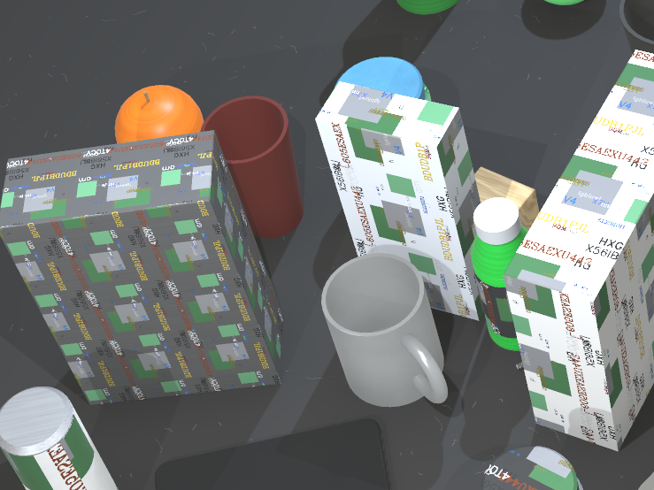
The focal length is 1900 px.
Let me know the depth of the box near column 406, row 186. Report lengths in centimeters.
roughly 126.2 centimetres
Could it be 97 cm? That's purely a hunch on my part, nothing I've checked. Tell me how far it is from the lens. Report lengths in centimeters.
roughly 126.2 centimetres
